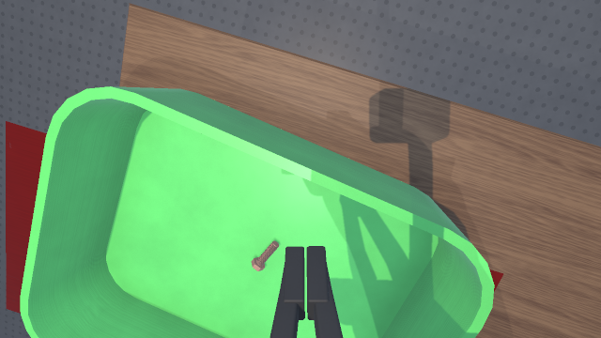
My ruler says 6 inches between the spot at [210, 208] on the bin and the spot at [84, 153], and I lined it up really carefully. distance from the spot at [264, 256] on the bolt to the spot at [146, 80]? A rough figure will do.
11 inches
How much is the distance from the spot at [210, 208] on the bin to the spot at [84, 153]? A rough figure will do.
6 inches
